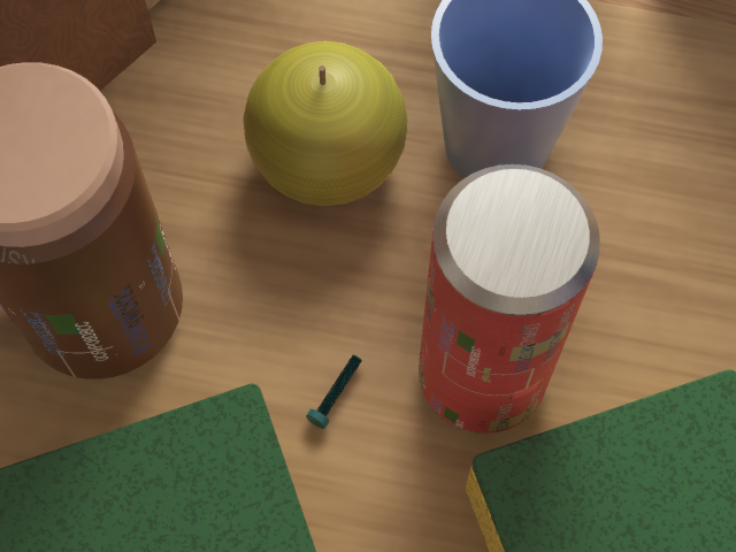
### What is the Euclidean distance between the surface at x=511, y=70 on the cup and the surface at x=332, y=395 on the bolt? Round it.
About 16 centimetres.

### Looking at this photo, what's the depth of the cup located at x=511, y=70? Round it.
About 53 centimetres.

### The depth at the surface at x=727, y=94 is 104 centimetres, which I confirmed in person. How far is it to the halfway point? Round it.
52 centimetres.

